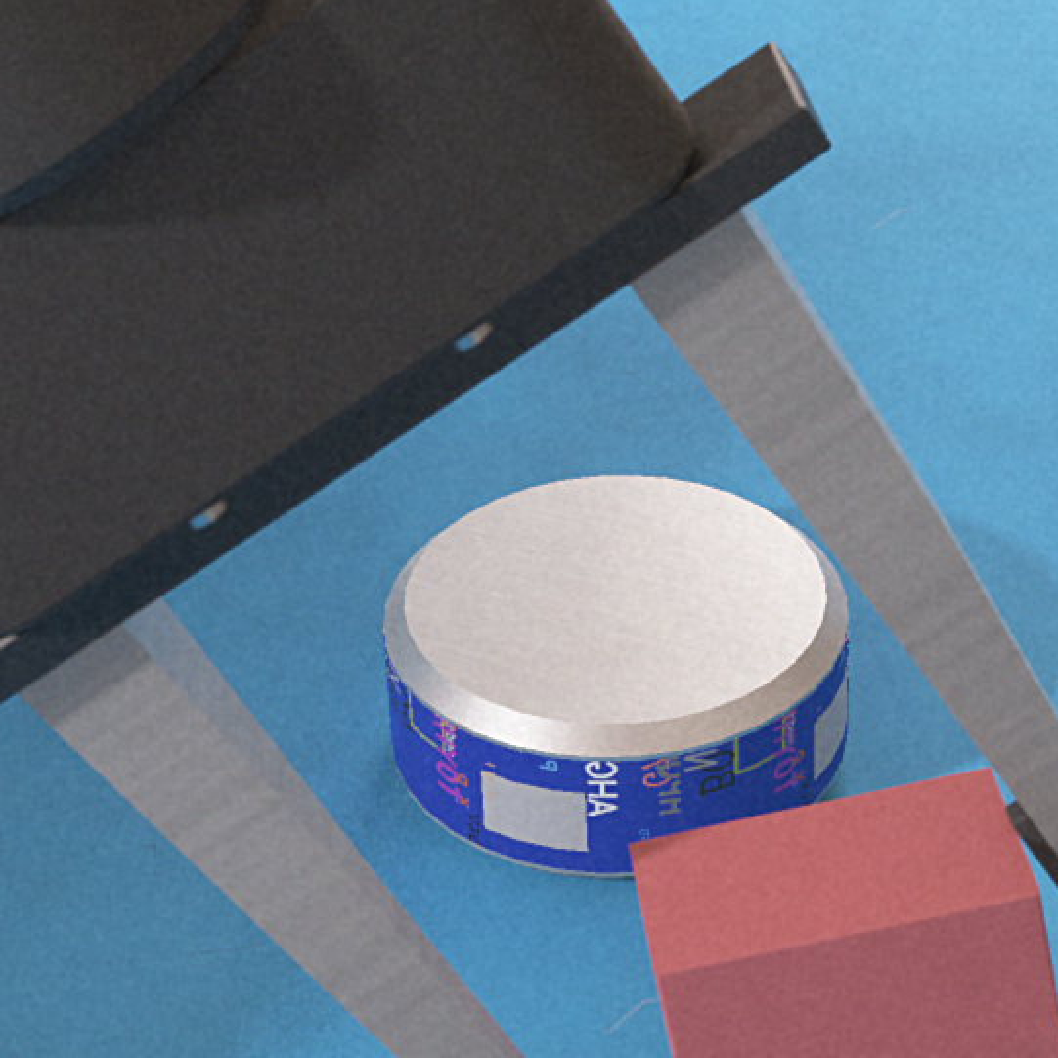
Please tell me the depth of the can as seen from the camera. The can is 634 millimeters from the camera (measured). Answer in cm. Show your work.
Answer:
Depth ≈ 63.4 cm (as stated)
No estimate is needed, so the answer is 63.4 cm.
